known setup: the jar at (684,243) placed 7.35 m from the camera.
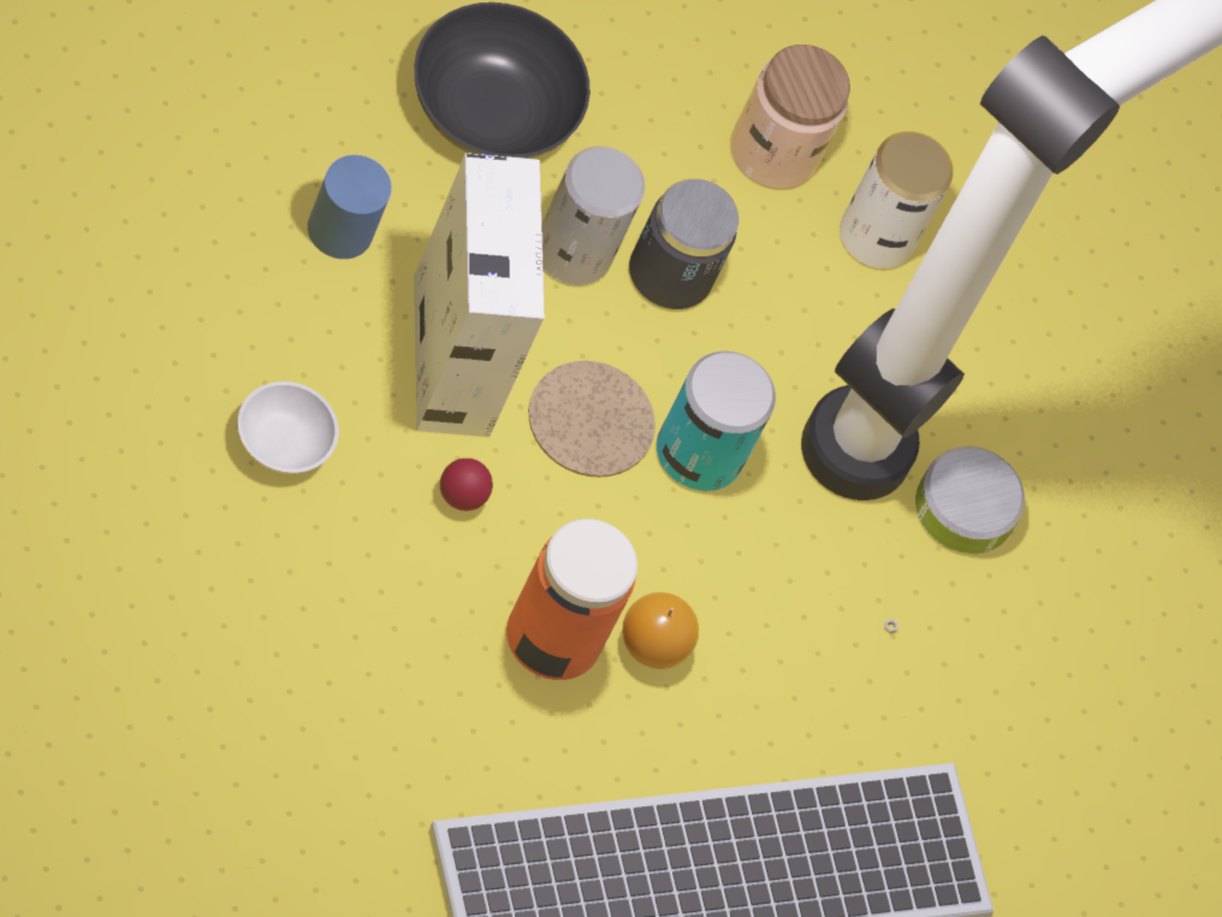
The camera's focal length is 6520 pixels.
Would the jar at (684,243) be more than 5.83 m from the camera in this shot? yep
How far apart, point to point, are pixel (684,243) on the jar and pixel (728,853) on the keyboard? about 0.71 m
